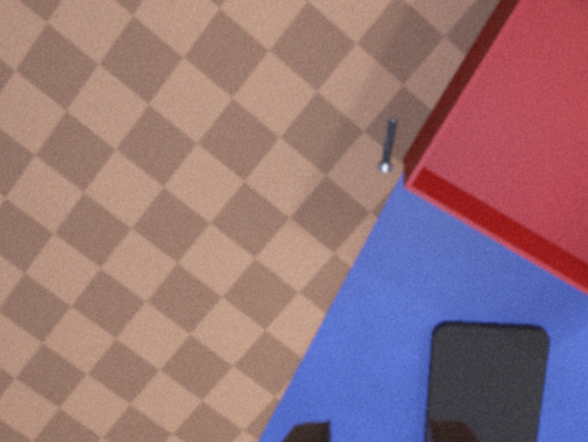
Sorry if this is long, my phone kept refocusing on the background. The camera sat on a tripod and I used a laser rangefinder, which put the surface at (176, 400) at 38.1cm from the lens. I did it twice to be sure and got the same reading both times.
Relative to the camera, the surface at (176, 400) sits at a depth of 38.1cm.
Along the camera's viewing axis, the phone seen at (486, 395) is 34.6cm out.
